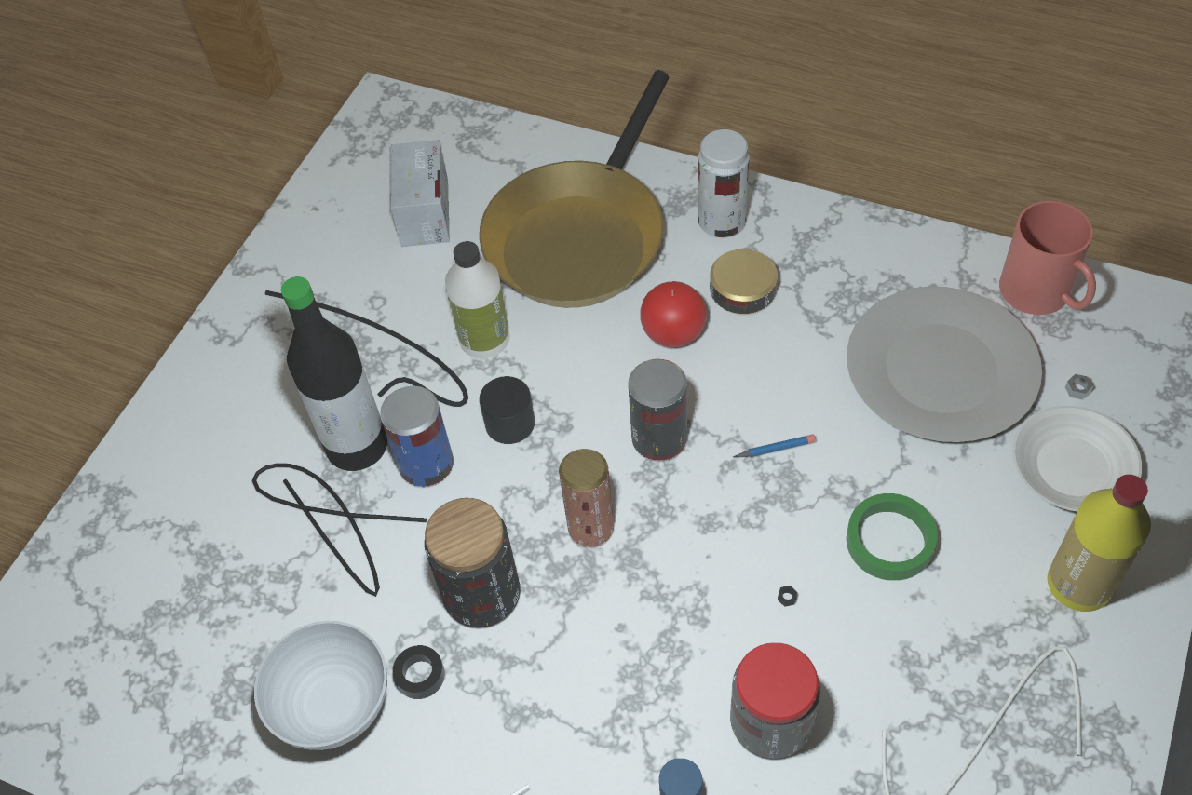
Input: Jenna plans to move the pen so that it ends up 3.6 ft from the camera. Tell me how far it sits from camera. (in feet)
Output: 5.1
